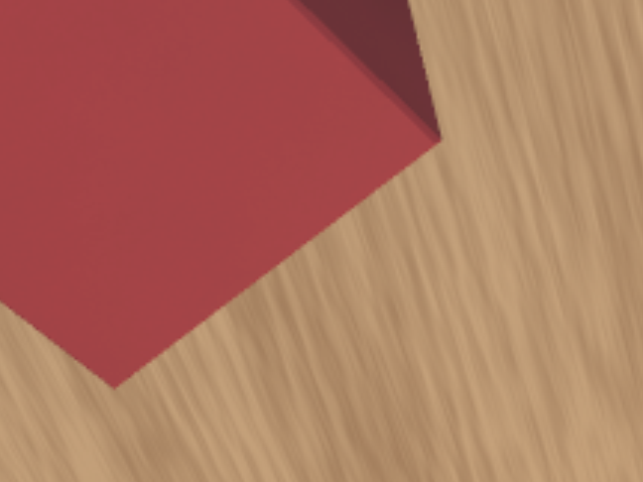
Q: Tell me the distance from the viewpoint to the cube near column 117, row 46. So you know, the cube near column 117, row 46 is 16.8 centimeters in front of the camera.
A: 16.8 centimeters
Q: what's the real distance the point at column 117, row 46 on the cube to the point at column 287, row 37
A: 1.9 centimeters
